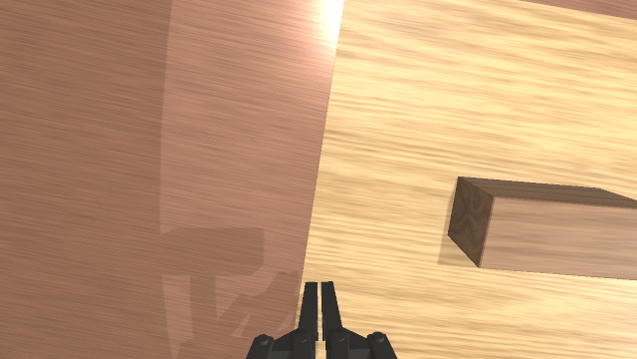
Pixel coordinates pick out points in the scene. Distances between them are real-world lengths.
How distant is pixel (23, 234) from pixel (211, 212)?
About 159 mm.
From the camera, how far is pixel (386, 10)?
About 244 mm.
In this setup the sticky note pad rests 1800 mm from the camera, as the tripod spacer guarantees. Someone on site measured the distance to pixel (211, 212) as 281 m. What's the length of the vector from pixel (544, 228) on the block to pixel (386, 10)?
About 182 mm.
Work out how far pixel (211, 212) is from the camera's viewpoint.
It looks closer to 281 mm, so I'd double-check that 281 m.
